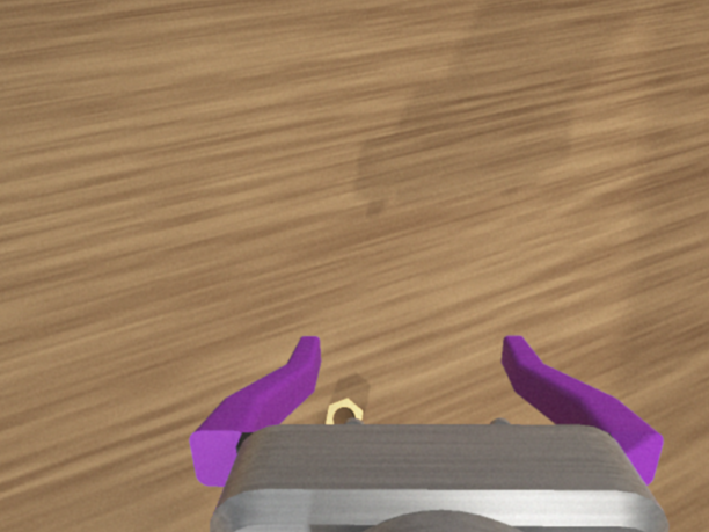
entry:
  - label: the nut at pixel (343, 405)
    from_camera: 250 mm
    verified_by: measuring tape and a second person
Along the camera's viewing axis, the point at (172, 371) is 257 mm out.
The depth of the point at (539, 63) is 377 mm.
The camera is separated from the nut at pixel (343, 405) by 250 mm.
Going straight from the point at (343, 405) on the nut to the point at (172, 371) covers 98 mm.
